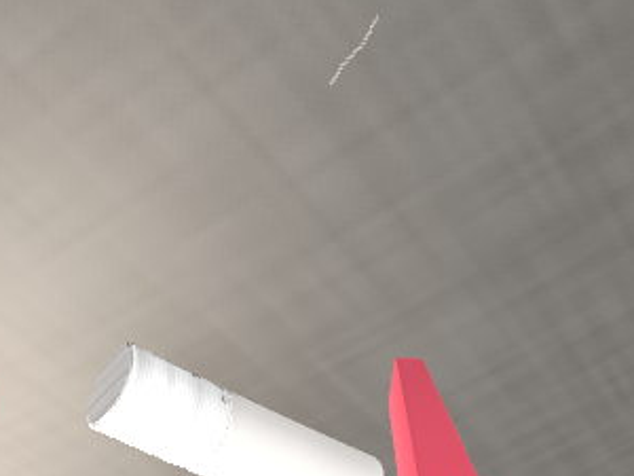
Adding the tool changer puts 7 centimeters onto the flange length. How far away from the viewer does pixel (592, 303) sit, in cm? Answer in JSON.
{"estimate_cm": 12.5}
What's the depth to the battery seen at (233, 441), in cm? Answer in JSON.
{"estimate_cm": 12}
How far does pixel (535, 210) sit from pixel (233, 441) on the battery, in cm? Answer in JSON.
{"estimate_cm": 5.6}
